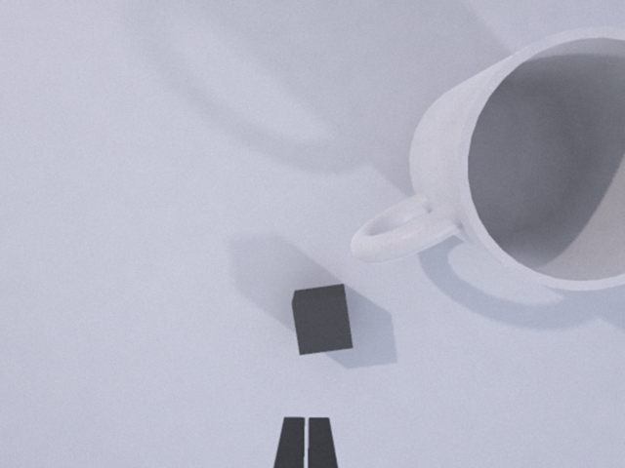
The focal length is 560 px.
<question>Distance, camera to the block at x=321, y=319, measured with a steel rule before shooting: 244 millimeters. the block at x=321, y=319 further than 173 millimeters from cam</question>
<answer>yes</answer>
